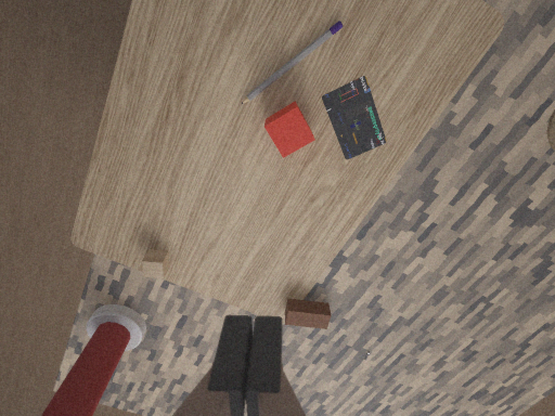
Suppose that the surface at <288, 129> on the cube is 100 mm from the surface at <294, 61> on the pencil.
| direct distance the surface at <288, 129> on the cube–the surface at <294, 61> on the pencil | 100 mm |
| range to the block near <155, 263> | 588 mm |
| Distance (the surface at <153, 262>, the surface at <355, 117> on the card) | 442 mm |
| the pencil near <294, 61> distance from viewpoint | 457 mm |
